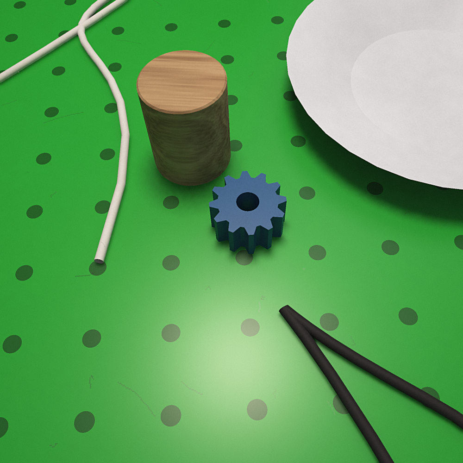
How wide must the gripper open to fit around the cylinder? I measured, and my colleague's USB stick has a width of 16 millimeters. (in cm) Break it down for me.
Distance ≈ 22.5 cm
Endpoints: (146, 128), (228, 107)
Size in pixels = √((228 - 146)² + (128 - 107)²) = 85 px
Focal length ≈ 500 px
Real size = distance × size in pixels / focal length = 22.5 × 85 / 500 = 3.8 cm
